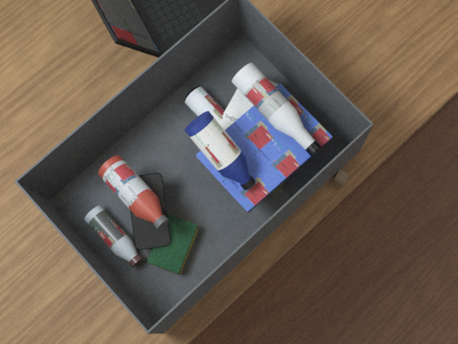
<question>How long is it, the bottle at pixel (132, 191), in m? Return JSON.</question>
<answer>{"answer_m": 0.18}</answer>
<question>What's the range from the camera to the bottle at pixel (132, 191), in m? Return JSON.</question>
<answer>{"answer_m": 1.5}</answer>
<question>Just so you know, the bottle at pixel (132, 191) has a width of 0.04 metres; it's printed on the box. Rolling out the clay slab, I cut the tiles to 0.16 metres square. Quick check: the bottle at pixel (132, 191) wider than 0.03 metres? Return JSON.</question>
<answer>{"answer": true}</answer>
